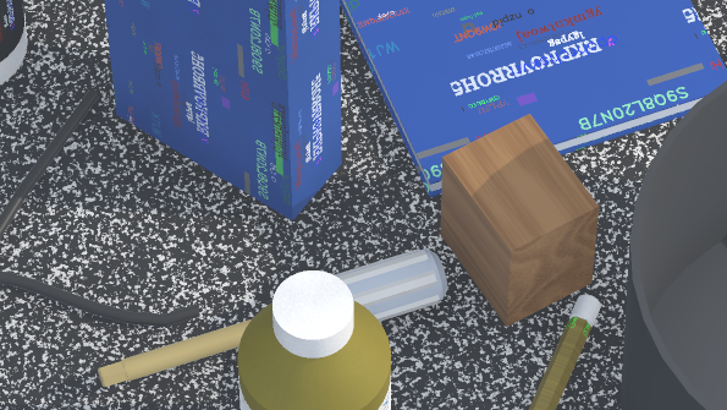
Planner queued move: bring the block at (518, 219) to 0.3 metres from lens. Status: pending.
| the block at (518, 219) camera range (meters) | 1.4 |
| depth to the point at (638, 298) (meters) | 1.3 |
